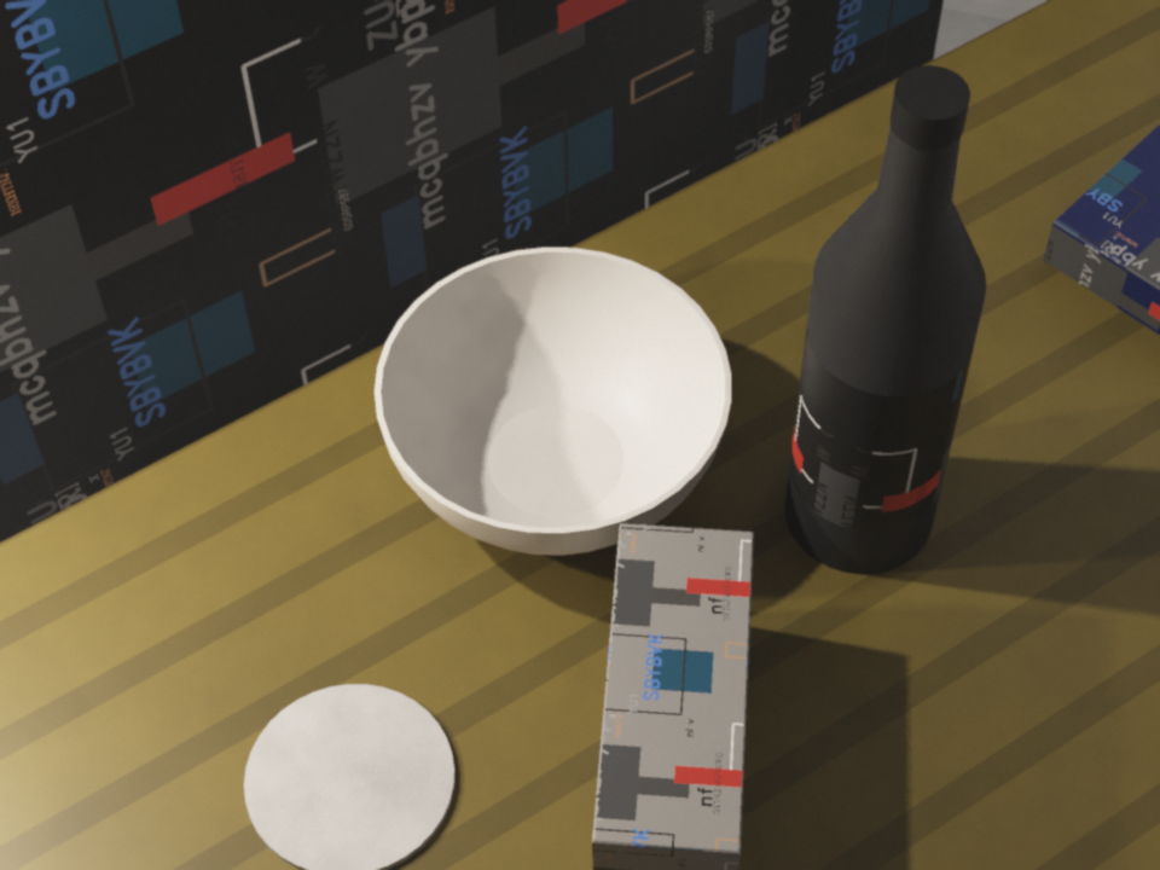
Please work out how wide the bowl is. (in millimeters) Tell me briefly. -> Approximately 176 mm.
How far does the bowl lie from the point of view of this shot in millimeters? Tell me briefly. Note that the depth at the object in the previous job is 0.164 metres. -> The depth is 1114 mm.
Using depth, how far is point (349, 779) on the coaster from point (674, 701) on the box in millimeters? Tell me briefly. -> Roughly 171 mm.
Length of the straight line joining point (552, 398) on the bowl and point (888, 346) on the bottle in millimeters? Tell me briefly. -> 257 mm or so.
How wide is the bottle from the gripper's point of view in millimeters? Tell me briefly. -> Something like 74 mm.
